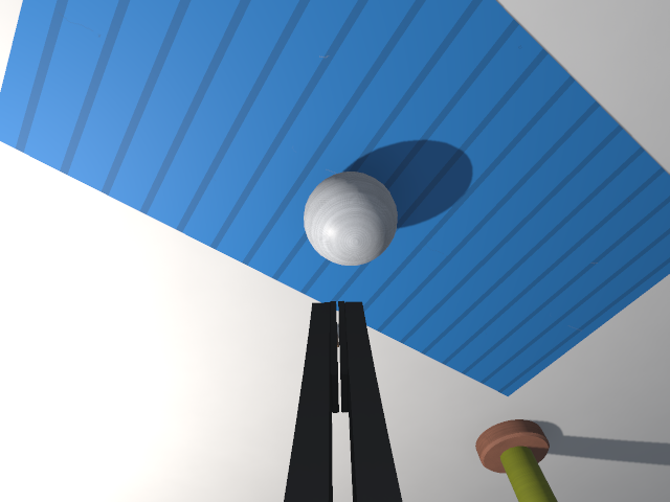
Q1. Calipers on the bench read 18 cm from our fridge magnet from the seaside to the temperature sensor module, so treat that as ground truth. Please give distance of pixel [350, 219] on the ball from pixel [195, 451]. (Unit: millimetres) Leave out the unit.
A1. 411

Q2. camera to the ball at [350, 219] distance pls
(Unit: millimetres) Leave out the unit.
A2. 252

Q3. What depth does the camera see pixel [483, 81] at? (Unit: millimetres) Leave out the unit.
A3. 275

